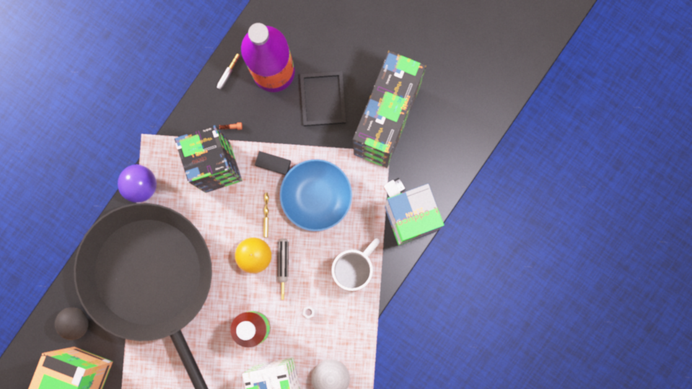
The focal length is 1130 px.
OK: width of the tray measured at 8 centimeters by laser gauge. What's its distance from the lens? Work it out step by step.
True size ≈ 8.0 cm (as stated)
Endpoints: (301, 100), (344, 97)
Size in the image = sqrt((344 - 301)^2 + (100 - 97)^2) = 43 px
Distance = focal length * true size / size in the image = 1130 * 8.0 / 43 = 210.2 cm
